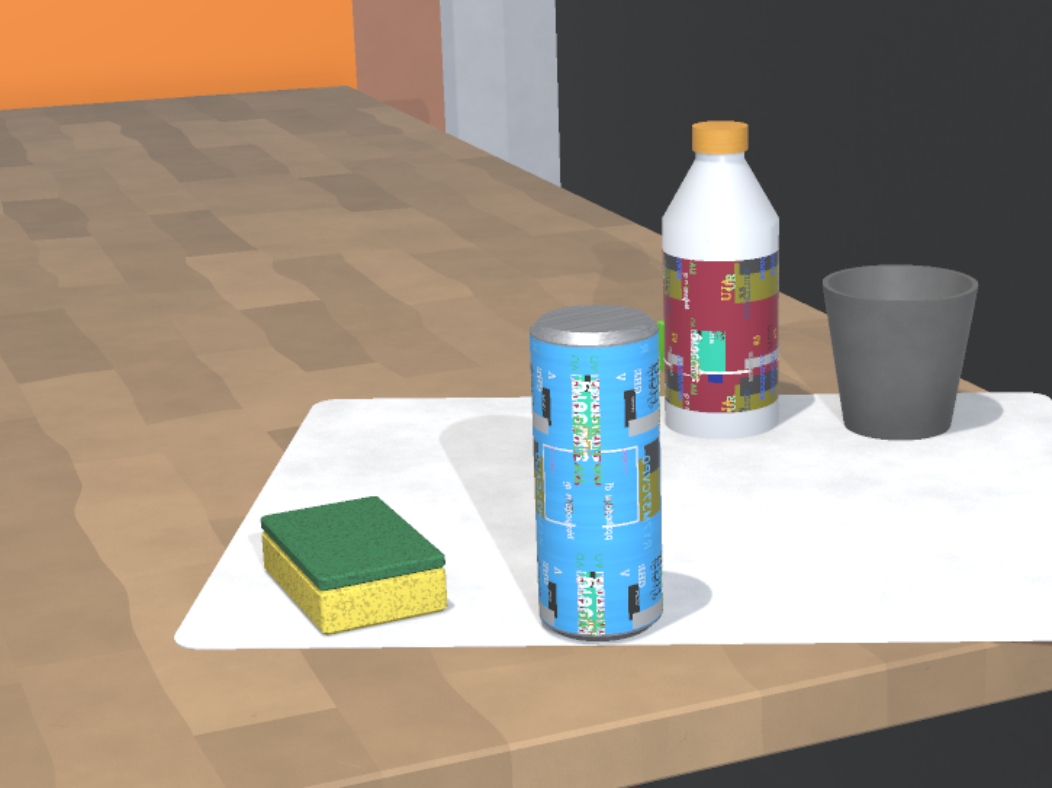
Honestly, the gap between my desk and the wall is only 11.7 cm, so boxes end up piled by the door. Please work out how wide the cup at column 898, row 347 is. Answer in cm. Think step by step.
Depth: about 107.9 cm
Opposite edges: (833, 352), (964, 352)
Size in the image = 964 - 833 = 131 px
Focal length: about 1990 px
Physical size = depth * size in the image / focal length = 107.9 * 131 / 1990 = 7.1 cm
